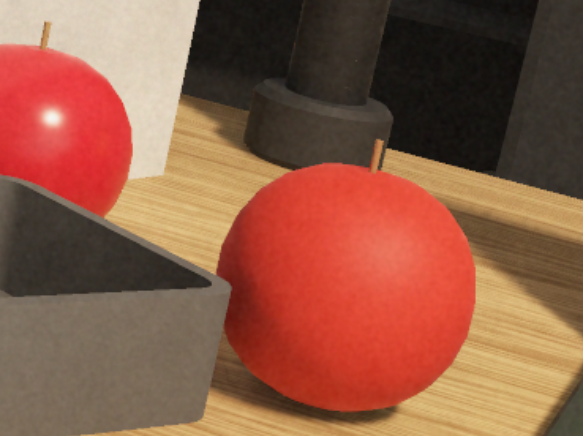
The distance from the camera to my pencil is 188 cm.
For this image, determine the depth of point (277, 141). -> I'd estimate 95 cm.
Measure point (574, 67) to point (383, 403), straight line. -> They're about 121 cm apart.
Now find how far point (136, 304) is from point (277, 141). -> Around 42 cm.
